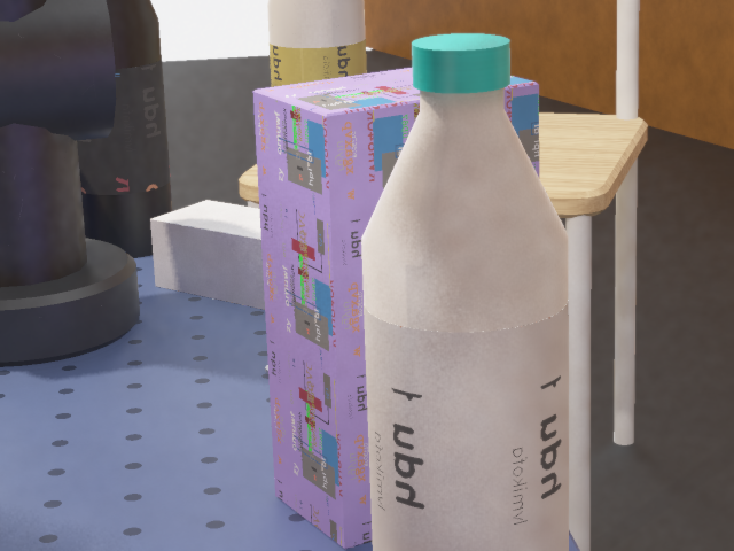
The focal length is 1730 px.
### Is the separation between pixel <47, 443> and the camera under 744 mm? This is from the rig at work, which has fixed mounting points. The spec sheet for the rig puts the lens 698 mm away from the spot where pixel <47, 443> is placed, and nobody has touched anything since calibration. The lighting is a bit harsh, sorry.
Yes.

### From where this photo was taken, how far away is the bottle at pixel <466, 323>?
473 mm.

